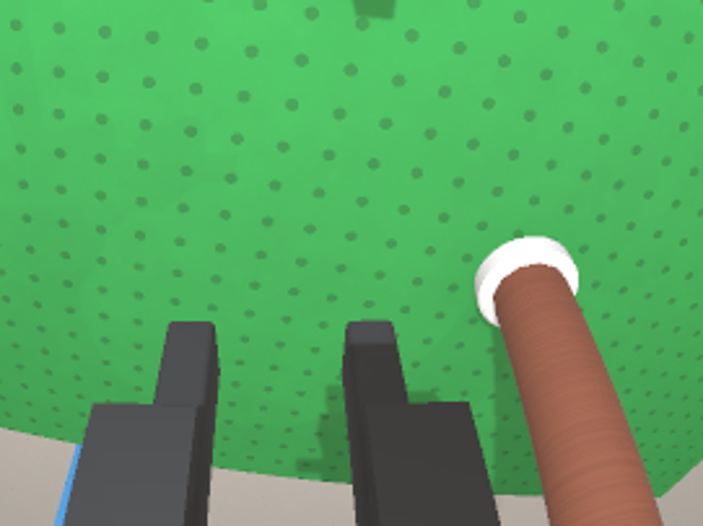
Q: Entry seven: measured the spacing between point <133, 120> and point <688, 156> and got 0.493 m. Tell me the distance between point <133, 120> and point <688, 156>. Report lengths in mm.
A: It's 493 millimeters.
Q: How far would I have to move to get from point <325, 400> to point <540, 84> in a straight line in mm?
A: It comes to 420 millimeters.
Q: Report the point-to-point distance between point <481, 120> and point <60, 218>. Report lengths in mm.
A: 380 millimeters
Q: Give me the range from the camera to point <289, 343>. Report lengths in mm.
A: That's 605 millimeters.
